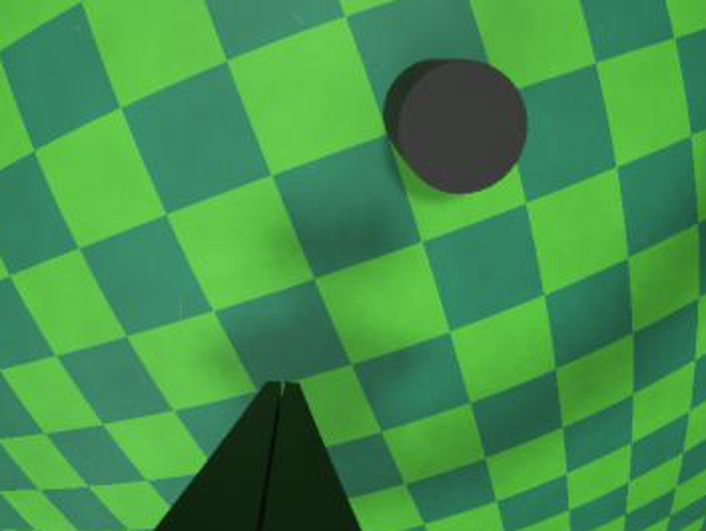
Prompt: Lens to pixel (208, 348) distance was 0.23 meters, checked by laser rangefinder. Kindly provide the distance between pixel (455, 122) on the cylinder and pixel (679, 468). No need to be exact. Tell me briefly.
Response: It comes to 0.35 meters.

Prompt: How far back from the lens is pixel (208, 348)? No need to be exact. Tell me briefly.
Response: Depth: 0.23 meters.

